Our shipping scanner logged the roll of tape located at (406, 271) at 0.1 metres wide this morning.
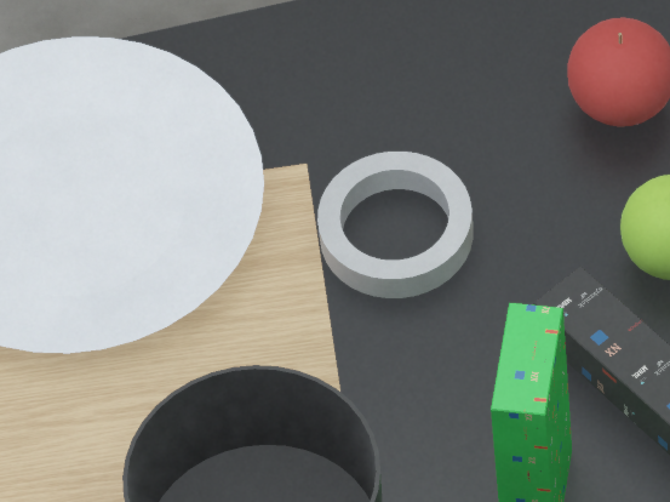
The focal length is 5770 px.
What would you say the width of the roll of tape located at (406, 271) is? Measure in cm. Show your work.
Actual size ≈ 10.0 cm (given)
So the width is 10.0 cm.
